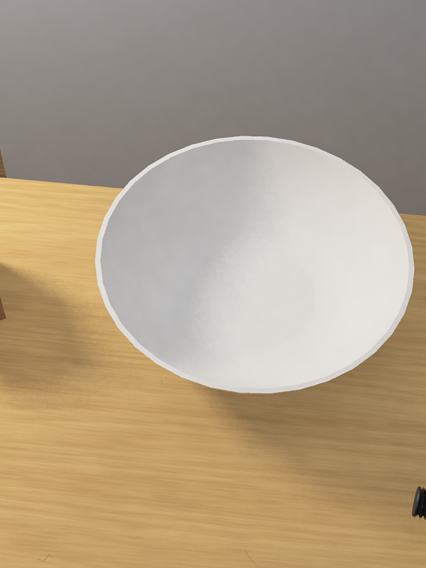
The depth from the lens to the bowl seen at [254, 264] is 67.1 cm.
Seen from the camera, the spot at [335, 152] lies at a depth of 117.8 cm.
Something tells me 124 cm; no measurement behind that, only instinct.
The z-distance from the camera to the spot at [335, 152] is 117.8 cm.
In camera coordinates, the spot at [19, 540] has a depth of 57 cm.
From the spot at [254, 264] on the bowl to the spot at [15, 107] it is 58.7 cm.
